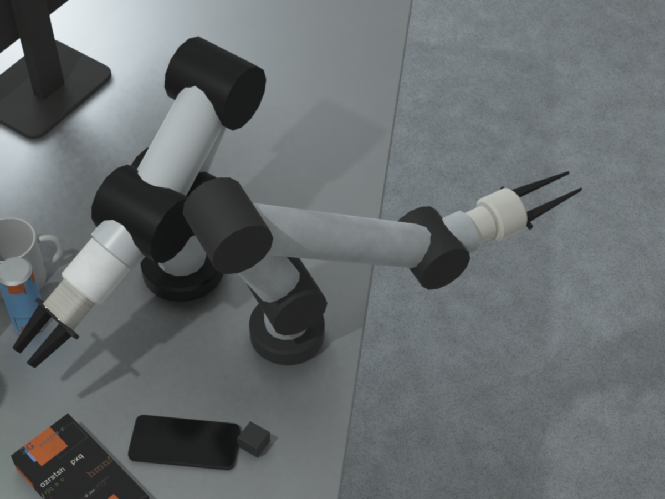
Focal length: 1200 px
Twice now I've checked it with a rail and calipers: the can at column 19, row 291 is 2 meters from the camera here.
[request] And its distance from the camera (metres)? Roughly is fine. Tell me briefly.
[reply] It's 2 meters.
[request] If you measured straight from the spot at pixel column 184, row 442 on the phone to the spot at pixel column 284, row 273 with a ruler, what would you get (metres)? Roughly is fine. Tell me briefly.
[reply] It comes to 0.3 meters.
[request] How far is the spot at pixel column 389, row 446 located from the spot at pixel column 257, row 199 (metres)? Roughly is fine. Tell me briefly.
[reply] It comes to 0.9 meters.
